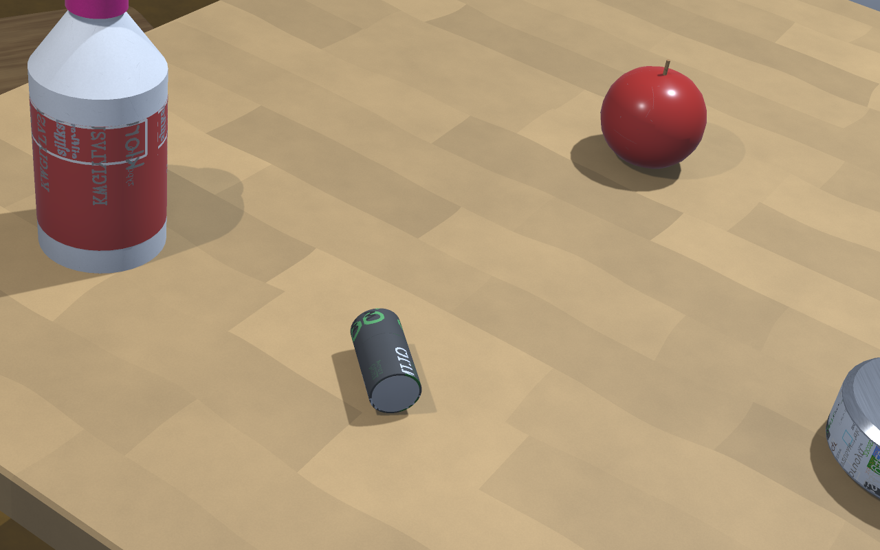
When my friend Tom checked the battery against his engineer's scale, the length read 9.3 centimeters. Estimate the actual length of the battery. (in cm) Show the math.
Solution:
Actual size = 9.3 cm (from the question)
No estimate is needed, so the answer is 9.3 cm.
